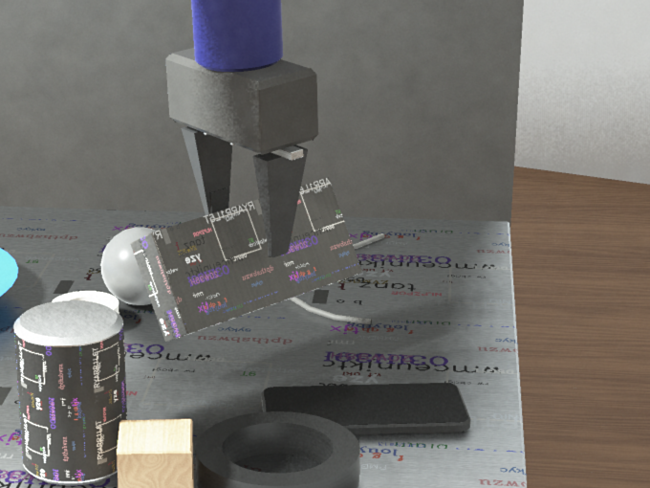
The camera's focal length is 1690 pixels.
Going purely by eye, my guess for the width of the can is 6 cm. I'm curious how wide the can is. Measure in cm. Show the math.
Distance ≈ 114.1 cm
Edges: (18, 394), (125, 390)
Size in pixels = √((125 - 18)² + (394 - 390)²) = 107 px
Physical size = distance · size in pixels / focal length = 114.1 · 107 / 1690 = 7.2 cm
